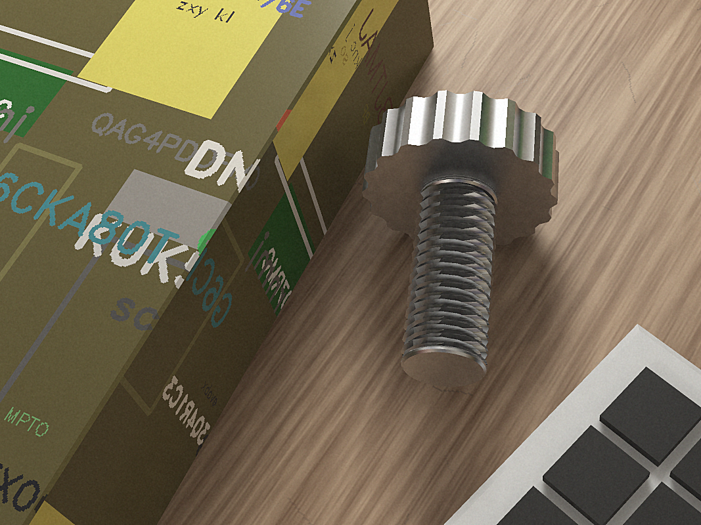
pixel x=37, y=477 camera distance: 0.208 metres
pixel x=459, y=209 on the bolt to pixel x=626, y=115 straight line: 0.074 metres
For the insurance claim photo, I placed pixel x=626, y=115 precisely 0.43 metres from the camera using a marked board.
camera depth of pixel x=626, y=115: 0.43 metres
